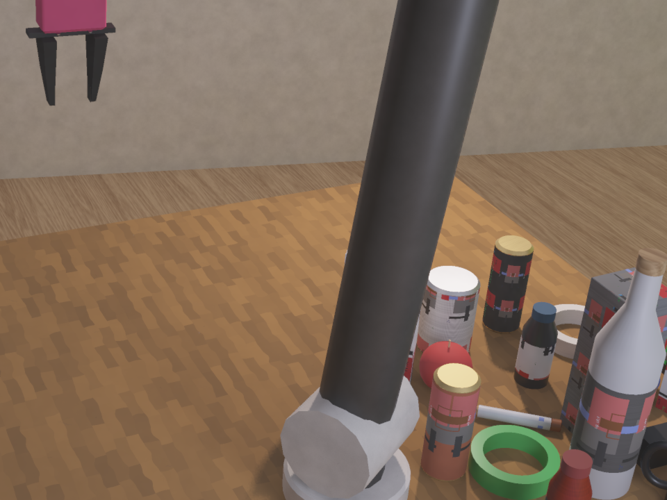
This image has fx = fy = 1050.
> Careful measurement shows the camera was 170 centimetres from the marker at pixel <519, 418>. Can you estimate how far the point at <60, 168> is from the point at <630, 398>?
384.7 centimetres
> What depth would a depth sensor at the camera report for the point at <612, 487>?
155.9 centimetres
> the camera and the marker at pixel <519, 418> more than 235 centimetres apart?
no
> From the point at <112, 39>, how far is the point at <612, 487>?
362.4 centimetres
